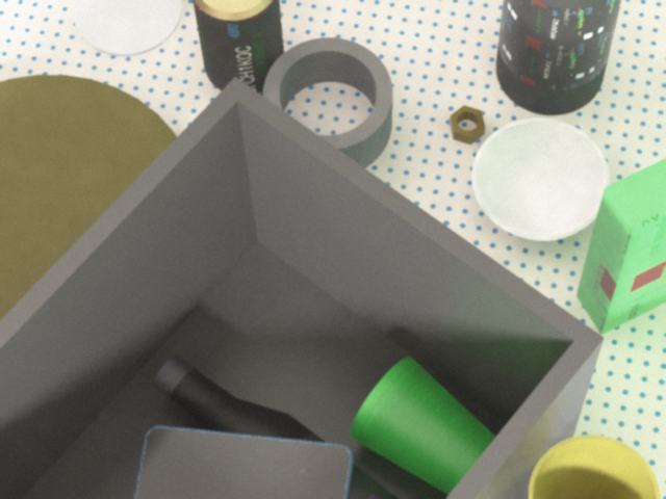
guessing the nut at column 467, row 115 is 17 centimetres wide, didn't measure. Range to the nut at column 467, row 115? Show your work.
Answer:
Real size ≈ 2.7 cm
Edges: (450, 129), (483, 121)
Size in pixels = √((483 - 450)² + (129 - 121)²) = 34 px
Focal length ≈ 1730 px
Depth = focal length · real size / size in pixels = 1730 · 2.7 / 34 = 137.4 cm
